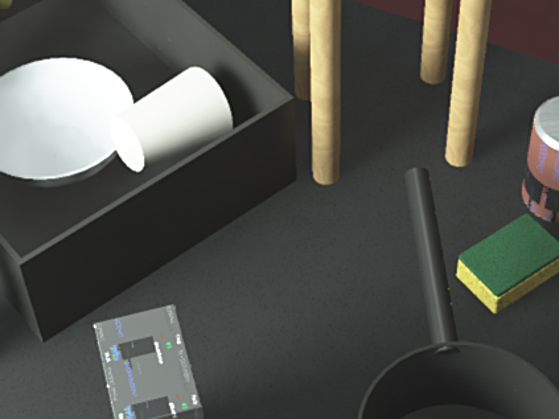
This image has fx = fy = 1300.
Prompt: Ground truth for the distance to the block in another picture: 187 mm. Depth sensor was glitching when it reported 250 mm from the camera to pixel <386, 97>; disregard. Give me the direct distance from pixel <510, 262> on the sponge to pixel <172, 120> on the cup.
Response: About 341 mm

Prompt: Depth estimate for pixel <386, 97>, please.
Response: About 1372 mm

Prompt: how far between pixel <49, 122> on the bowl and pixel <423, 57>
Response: About 398 mm

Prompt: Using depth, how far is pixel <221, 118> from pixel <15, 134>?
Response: About 235 mm

